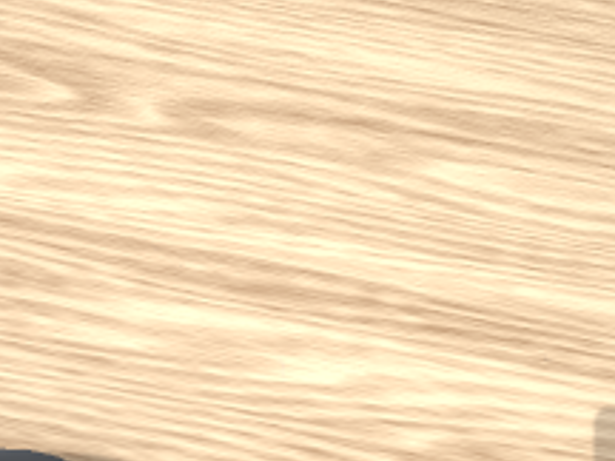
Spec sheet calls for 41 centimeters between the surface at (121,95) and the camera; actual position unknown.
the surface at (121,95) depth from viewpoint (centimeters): 21.3
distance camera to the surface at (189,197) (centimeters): 19.4
